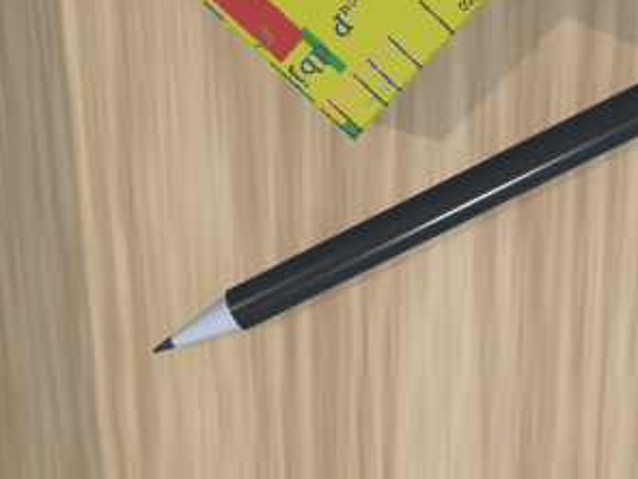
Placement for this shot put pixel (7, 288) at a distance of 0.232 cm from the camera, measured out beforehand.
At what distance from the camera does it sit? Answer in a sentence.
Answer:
That 0.232 cm doesn't fit this picture. I'd estimate 0.232 m.
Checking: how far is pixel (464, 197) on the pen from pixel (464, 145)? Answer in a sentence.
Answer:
That's roughly 0.013 m.
